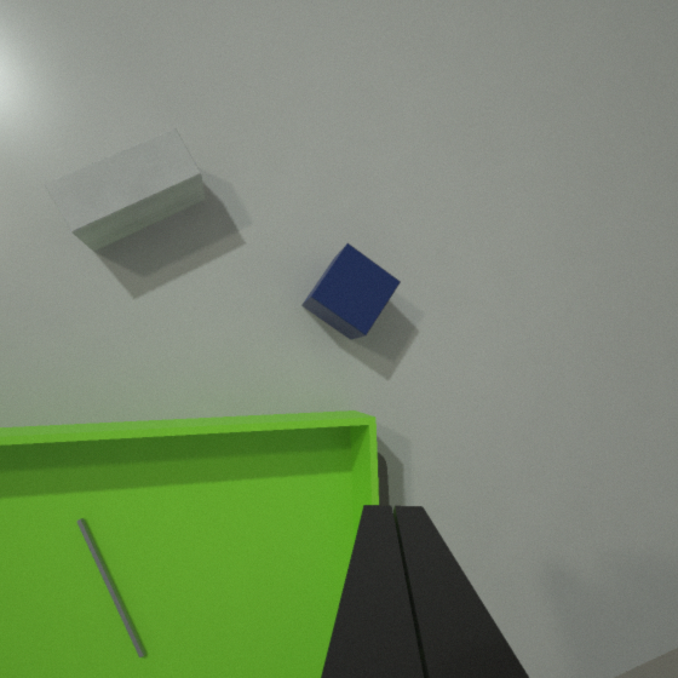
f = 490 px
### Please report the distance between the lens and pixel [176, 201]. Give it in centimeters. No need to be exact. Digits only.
28

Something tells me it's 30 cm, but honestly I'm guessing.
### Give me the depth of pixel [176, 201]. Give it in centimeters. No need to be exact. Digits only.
28

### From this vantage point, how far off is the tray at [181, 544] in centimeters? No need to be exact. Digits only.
28

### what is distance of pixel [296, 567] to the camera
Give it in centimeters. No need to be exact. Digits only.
29

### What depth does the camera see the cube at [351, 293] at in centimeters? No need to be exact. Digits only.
27

